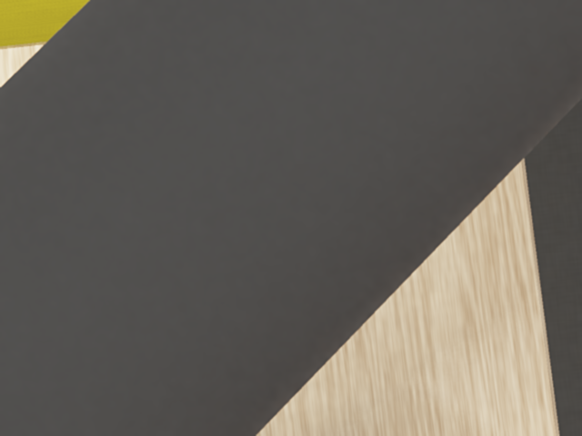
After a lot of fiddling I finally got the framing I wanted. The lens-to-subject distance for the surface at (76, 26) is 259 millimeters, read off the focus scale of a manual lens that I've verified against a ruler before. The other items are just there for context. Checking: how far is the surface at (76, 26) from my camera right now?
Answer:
259 millimeters
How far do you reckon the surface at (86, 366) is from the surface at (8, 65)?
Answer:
658 millimeters
